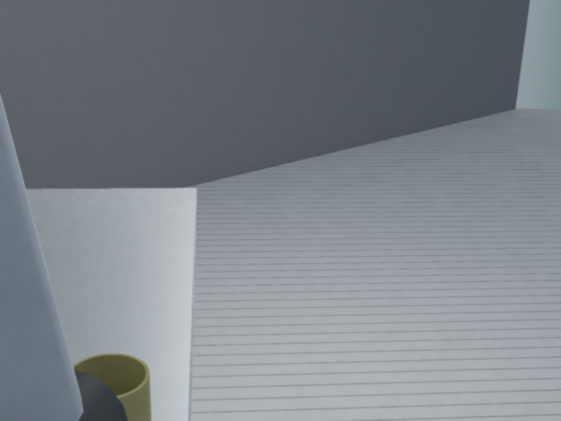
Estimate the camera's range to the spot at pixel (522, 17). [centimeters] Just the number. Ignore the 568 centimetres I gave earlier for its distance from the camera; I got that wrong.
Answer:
505
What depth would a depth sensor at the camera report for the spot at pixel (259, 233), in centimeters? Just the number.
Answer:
328
